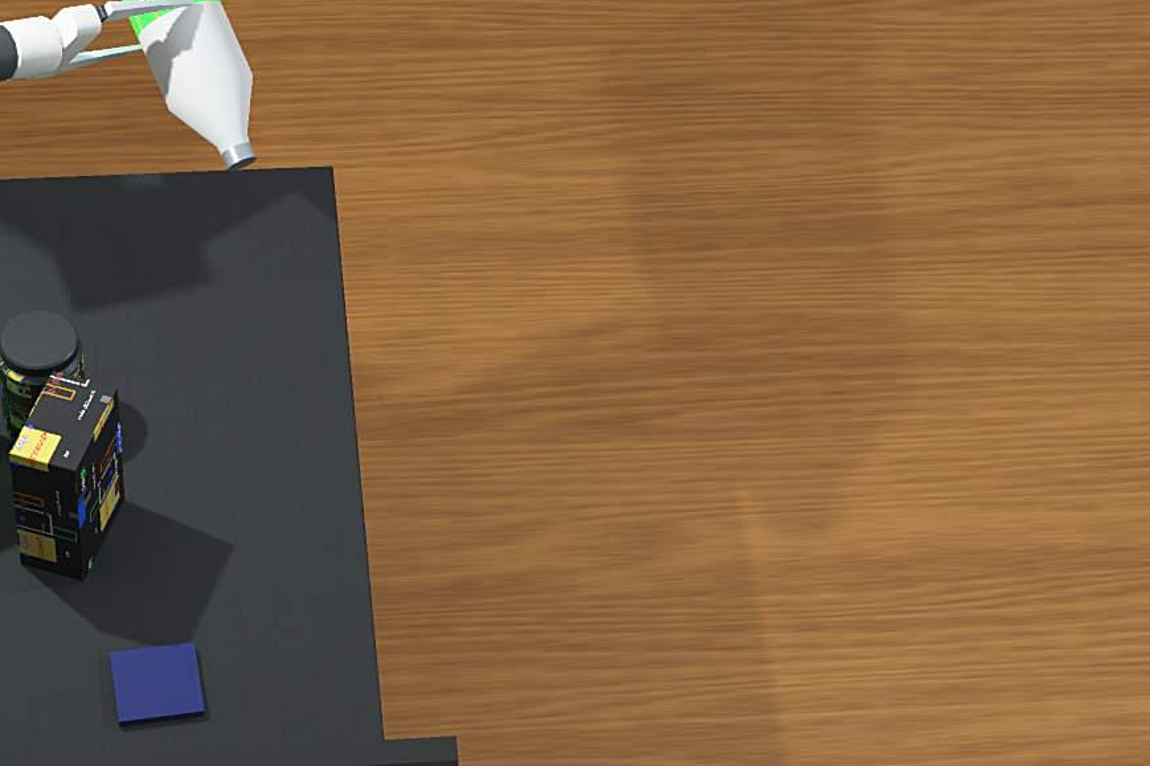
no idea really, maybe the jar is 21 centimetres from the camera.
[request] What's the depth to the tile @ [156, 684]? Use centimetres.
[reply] ~290 cm.
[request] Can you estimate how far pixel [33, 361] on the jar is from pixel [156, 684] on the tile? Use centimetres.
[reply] ~33 cm.
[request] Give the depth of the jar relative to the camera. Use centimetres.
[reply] ~301 cm.
